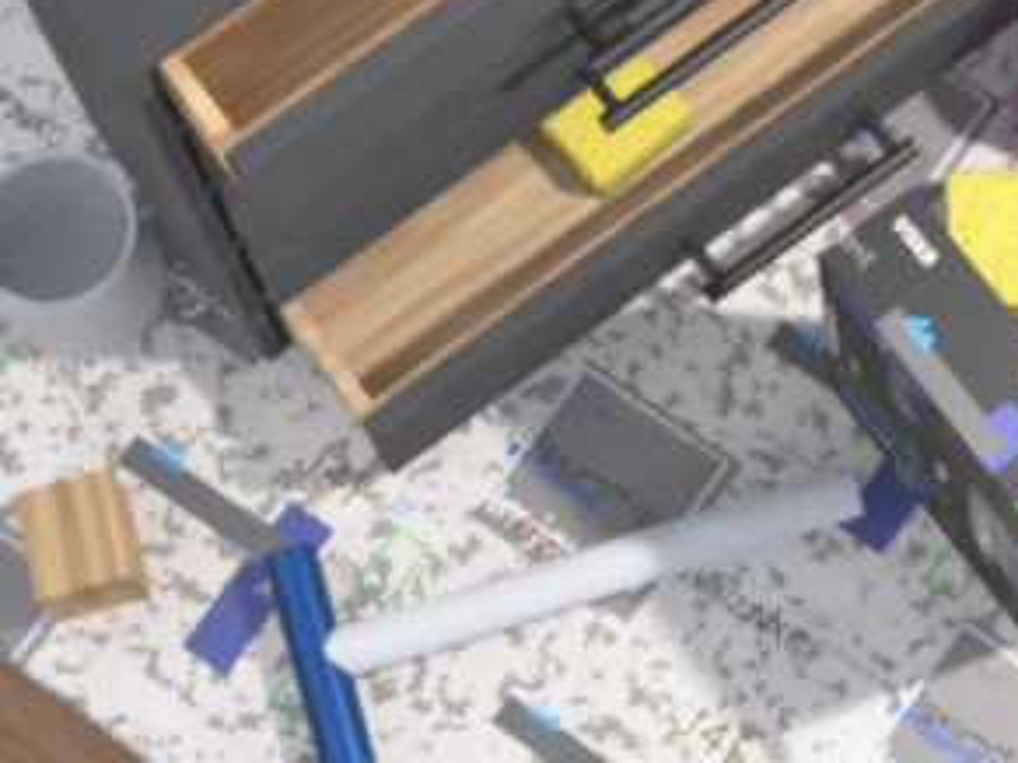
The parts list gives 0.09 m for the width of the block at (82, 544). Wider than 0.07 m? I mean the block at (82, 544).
yes
